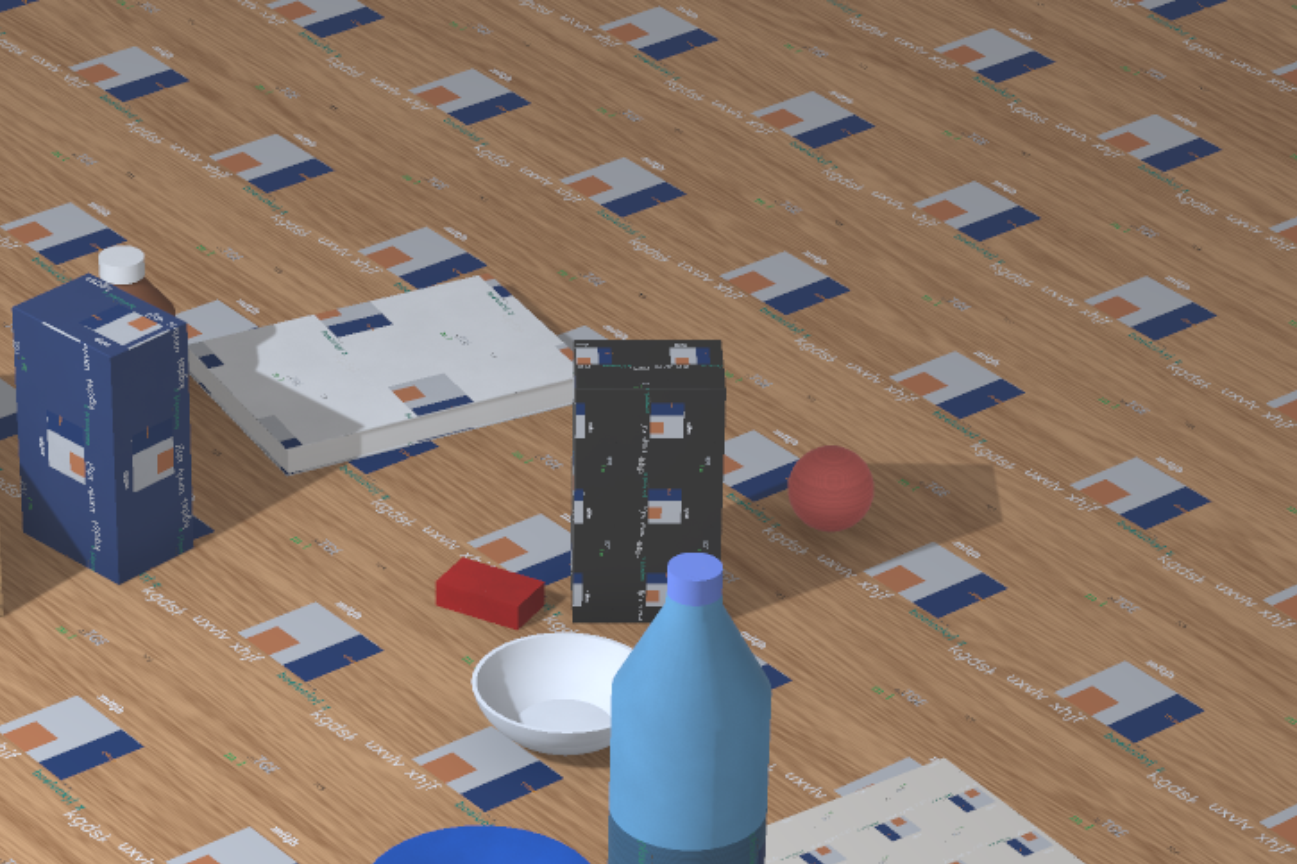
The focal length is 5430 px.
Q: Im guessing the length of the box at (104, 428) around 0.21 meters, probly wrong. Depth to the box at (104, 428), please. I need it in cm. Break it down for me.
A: True span ~ 19.2 cm
Endpoints: (98, 279), (108, 578)
Span in pixels = sqrt((108 - 98)**2 + (578 - 279)**2) = 299 px
Distance from the camera = focal length * true span / span in pixels = 5430 * 19.2 / 299 = 348.7 cm
